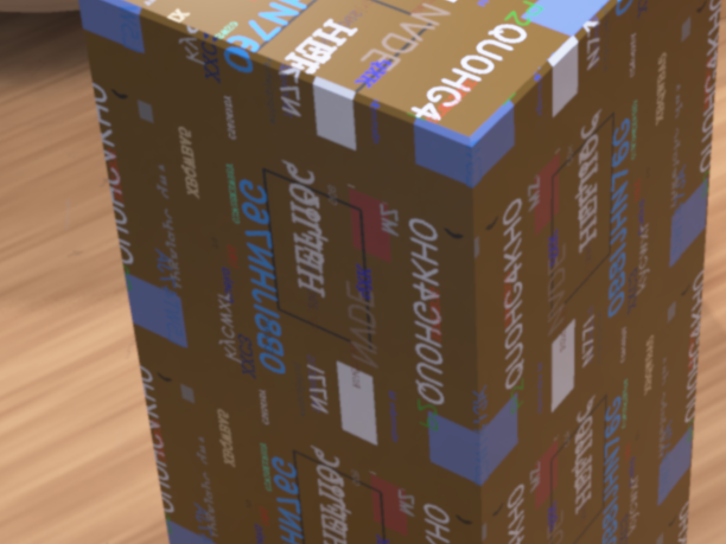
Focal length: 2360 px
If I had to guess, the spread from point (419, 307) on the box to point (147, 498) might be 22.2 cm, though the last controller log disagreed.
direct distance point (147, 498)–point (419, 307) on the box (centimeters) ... 19
